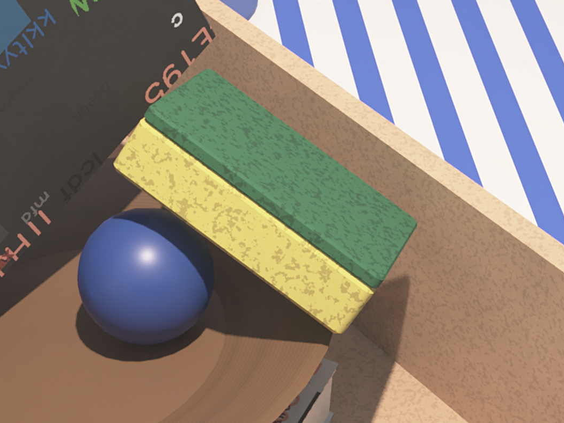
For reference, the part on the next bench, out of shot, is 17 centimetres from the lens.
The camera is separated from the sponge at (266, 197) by 55 centimetres.
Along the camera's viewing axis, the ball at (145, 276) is 58 centimetres out.
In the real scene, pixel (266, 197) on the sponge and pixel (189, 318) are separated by 7 centimetres, point to point.
